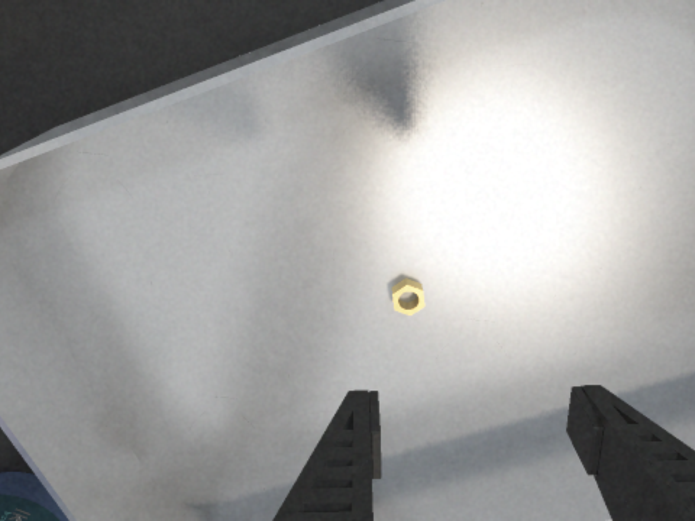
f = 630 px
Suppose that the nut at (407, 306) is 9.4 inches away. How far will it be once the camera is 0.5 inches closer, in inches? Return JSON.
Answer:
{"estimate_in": 8.9}
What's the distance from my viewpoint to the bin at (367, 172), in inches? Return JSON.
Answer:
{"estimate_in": 8.7}
